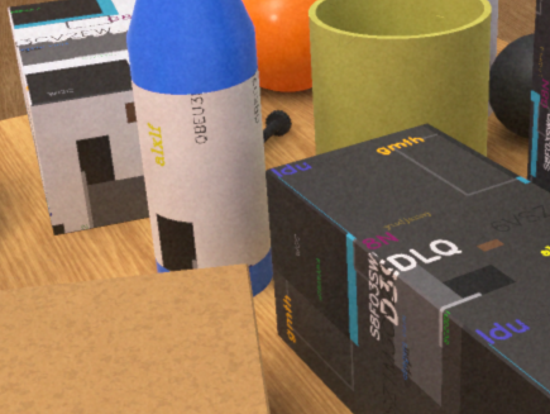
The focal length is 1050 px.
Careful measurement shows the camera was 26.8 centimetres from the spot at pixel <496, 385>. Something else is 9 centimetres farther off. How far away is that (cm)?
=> 35.8 centimetres
